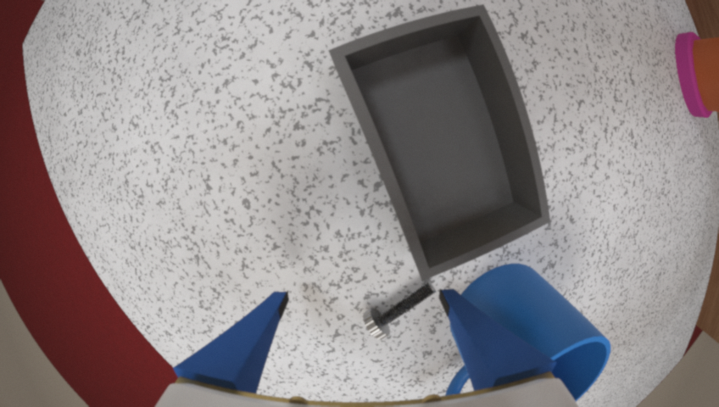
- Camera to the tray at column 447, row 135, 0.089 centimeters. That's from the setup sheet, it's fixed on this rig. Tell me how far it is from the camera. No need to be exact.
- I think there's been a mix-up: it looks like 13 centimeters, not 0.089 centimeters.
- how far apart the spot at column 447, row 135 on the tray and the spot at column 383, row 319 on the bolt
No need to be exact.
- 10 centimeters
